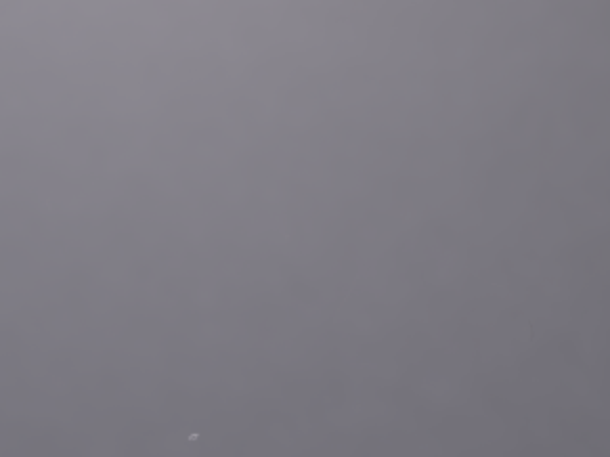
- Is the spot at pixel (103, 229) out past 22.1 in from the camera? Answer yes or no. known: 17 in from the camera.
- no
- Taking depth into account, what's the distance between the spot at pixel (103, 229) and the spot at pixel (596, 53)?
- 9.2 in
